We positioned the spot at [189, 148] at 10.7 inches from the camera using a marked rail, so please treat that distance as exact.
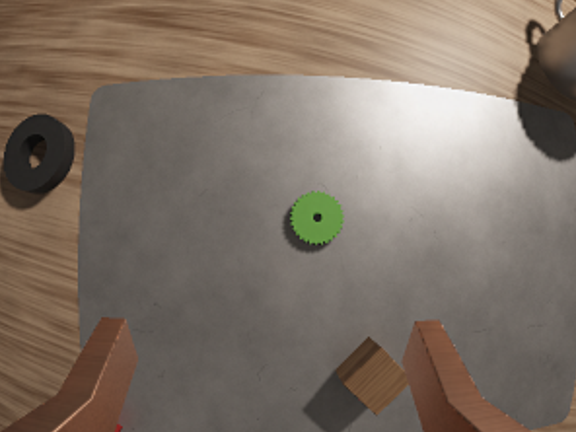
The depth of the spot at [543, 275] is 10.7 inches.
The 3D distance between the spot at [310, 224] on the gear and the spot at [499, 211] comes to 6.2 inches.
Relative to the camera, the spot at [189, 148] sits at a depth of 10.7 inches.
